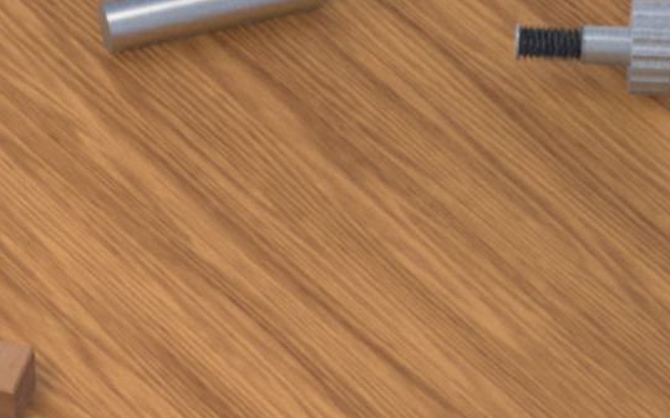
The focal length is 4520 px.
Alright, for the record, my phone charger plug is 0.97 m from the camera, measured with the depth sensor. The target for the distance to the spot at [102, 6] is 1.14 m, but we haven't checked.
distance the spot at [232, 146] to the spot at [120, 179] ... 0.06 m.
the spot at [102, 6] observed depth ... 2.27 m.
